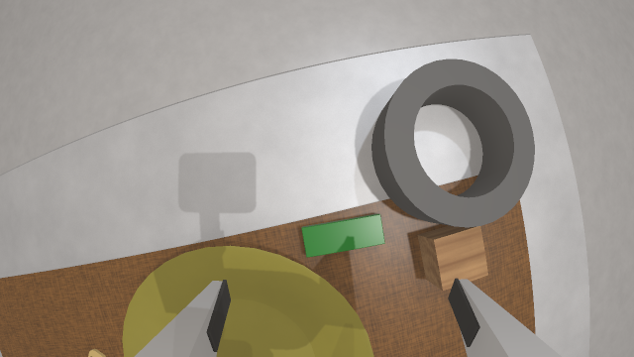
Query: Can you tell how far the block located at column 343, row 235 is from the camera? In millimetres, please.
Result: 228 millimetres
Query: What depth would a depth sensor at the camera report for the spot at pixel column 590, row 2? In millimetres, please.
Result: 991 millimetres
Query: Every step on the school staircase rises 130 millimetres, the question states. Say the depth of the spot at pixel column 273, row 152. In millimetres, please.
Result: 249 millimetres
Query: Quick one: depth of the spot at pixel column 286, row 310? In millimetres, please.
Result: 233 millimetres
